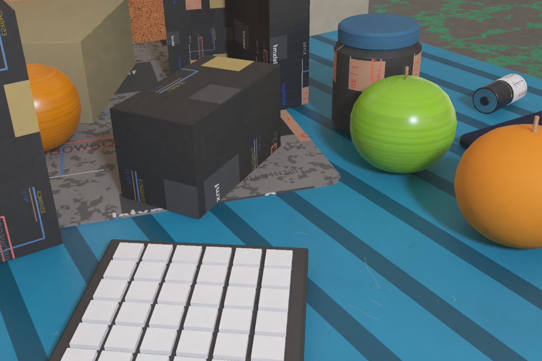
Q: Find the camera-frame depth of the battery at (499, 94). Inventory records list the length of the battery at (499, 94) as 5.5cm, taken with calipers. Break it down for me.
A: Actual size = 5.5 cm (as stated)
Edges: (474, 105), (524, 80)
Size in pixels = sqrt((524 - 474)^2 + (105 - 80)^2) = 56 px
Focal length: about 620 px
Distance = focal length * actual size / size in pixels = 620 * 5.5 / 56 = 60.9 cm
